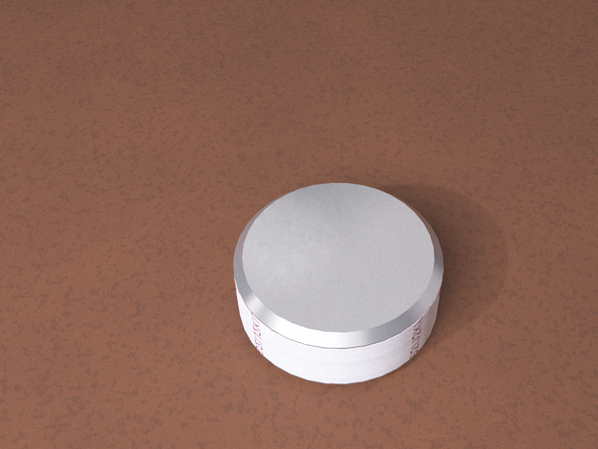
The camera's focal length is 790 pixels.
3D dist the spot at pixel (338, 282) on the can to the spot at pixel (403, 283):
1 inch
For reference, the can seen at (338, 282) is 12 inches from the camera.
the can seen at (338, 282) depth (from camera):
12 inches
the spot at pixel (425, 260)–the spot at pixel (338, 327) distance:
1.8 inches
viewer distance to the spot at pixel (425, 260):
12.2 inches
